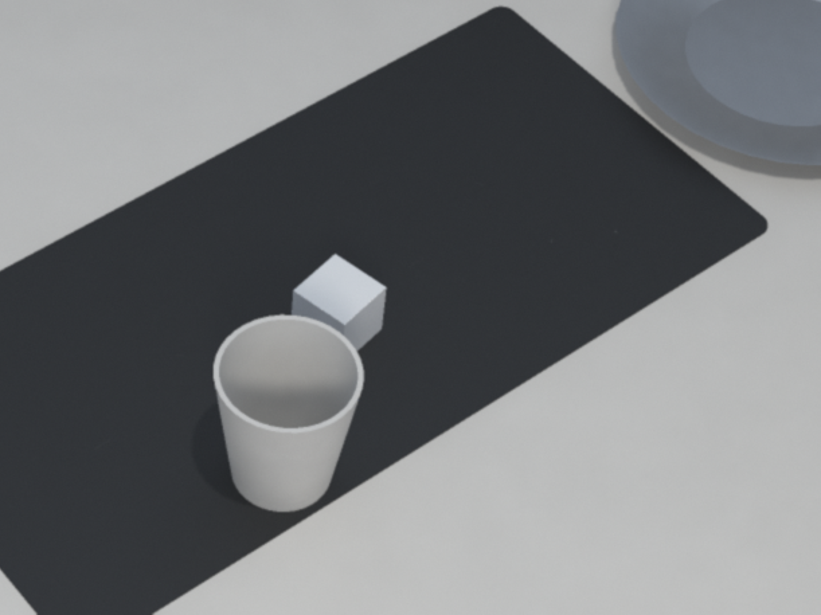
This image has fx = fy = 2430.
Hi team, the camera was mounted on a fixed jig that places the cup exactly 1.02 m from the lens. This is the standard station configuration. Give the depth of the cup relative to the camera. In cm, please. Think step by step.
Depth = 102.0 cm (from the question)
No estimate is needed, so the answer is 102.0 cm.
